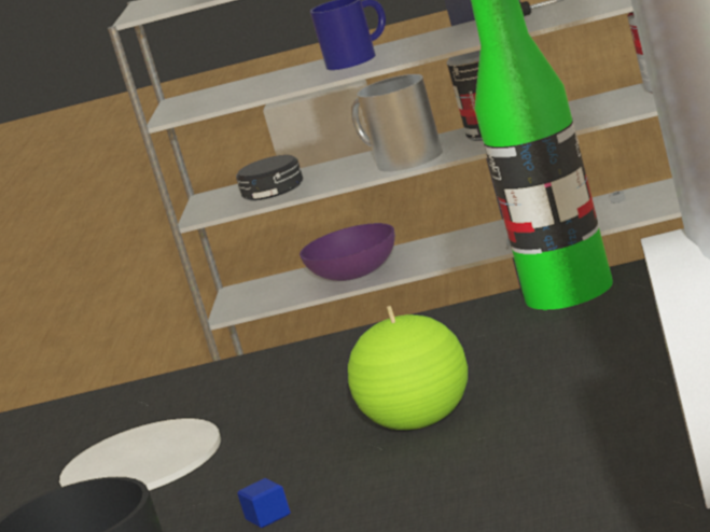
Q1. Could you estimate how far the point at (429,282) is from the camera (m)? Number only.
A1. 3.673

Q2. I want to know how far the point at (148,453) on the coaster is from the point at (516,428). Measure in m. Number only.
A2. 0.251

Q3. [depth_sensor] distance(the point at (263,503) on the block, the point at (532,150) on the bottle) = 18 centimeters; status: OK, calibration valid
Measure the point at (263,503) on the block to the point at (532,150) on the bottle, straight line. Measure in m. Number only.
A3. 0.18

